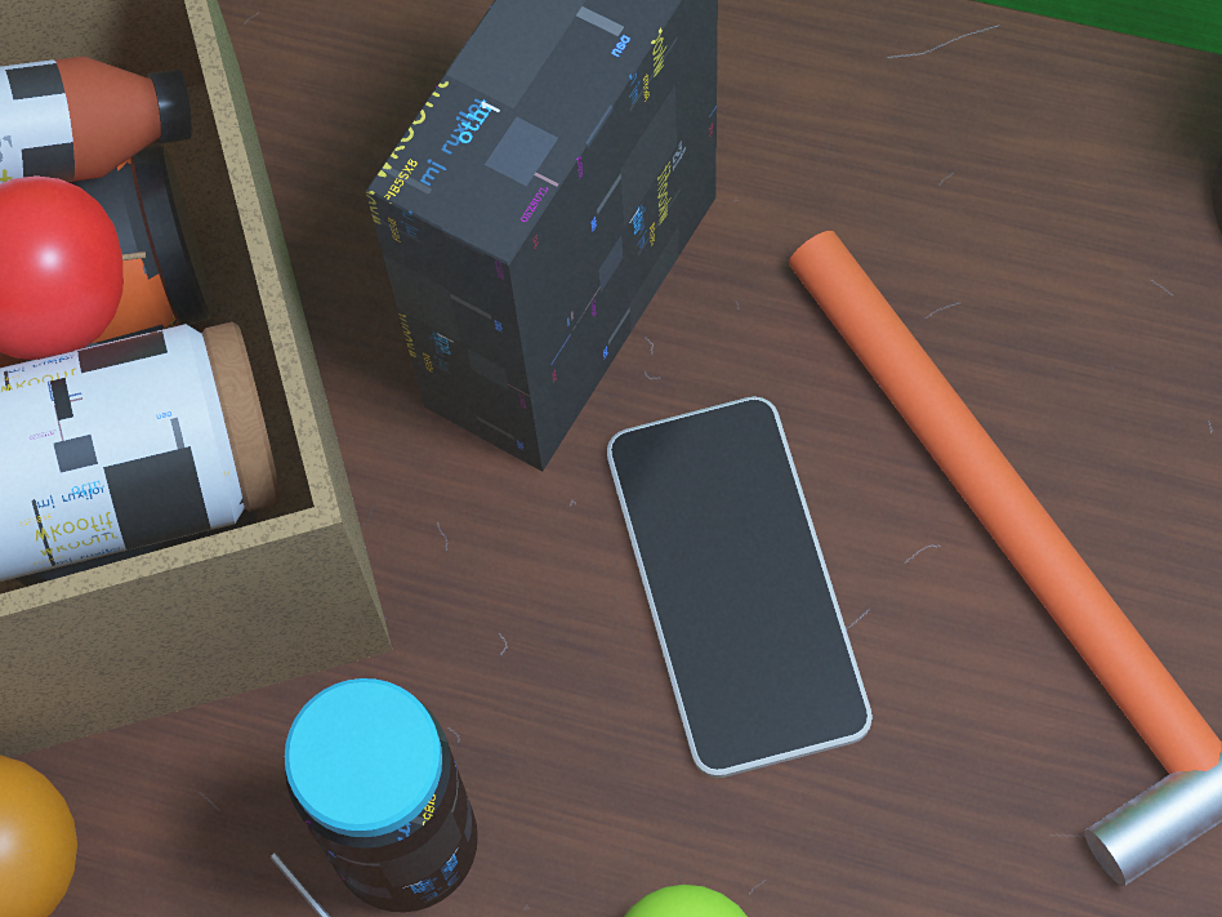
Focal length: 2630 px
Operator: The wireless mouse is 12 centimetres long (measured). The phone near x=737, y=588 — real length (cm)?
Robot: 15.8 centimeters
